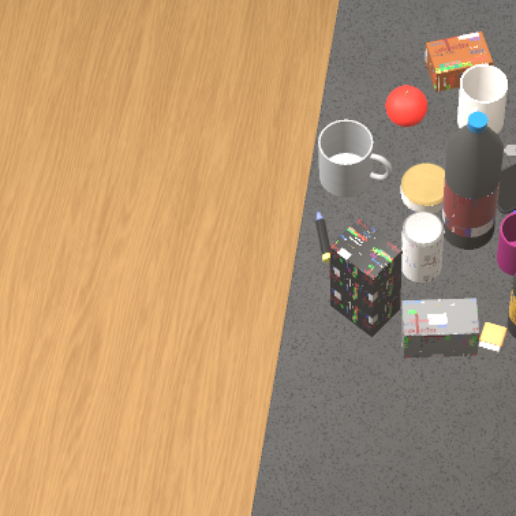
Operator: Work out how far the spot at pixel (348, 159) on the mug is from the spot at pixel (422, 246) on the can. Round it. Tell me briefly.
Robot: Looks like 0.3 m.
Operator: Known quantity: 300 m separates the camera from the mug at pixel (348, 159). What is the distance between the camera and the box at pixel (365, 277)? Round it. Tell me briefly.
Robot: Roughly 2.9 m.
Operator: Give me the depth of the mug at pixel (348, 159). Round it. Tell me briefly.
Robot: I think there's been a mix-up: it looks like 3.2 m, not 300 m.
